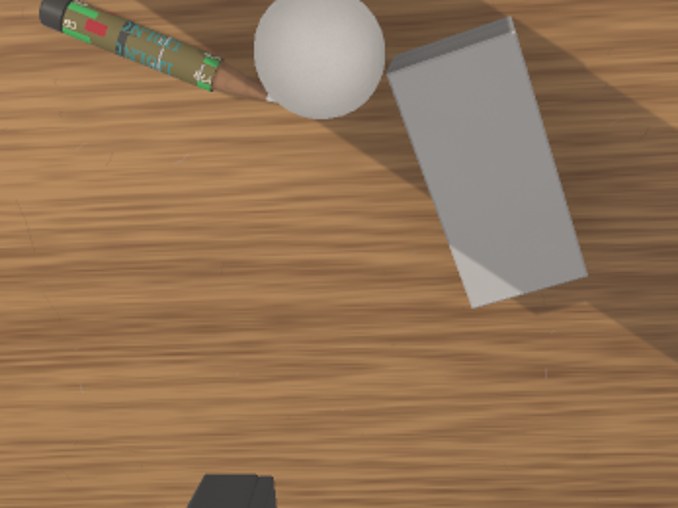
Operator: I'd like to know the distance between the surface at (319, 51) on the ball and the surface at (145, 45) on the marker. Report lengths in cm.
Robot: roughly 7 cm
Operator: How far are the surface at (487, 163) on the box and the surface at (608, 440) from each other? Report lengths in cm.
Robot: roughly 15 cm
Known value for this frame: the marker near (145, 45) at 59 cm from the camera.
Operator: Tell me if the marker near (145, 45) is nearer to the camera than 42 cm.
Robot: nope
